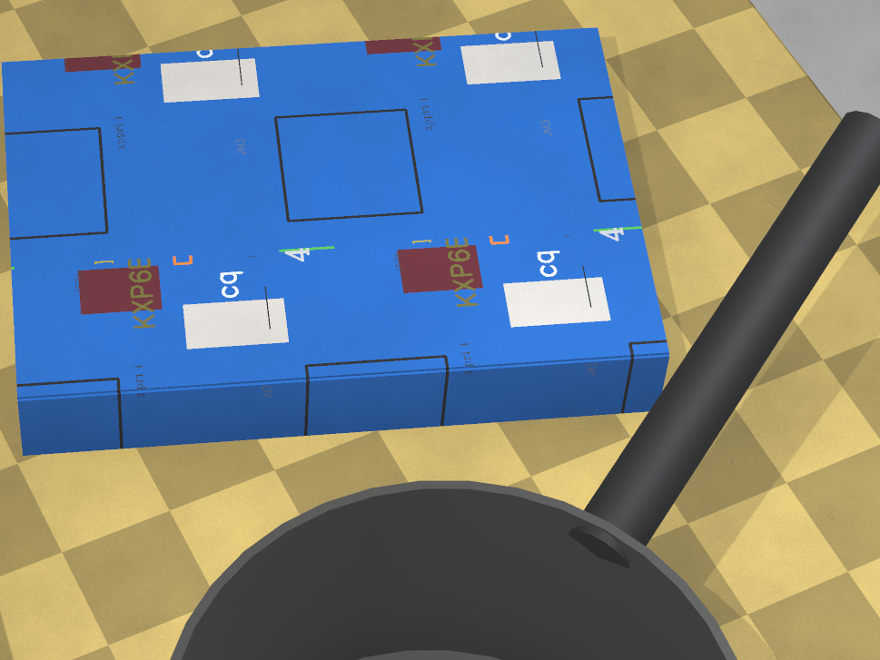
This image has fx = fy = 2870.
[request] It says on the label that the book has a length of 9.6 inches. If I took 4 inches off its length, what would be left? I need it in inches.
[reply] 5.6 inches.
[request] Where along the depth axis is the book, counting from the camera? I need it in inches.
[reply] 43.6 inches.
